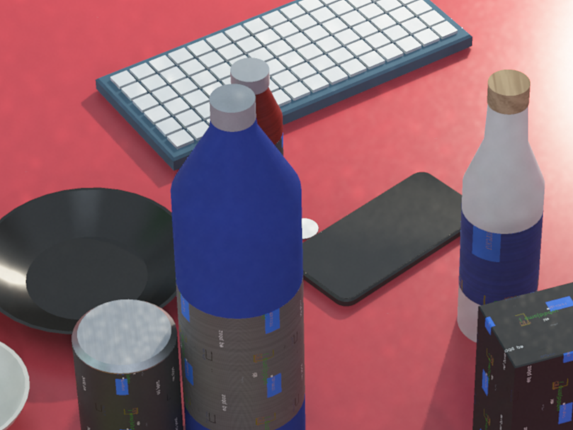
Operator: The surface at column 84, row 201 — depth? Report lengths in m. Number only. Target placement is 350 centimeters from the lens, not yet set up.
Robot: 1.99
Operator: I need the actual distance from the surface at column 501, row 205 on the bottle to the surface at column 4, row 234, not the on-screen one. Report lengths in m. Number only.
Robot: 0.41
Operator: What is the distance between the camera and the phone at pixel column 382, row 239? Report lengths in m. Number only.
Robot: 1.97
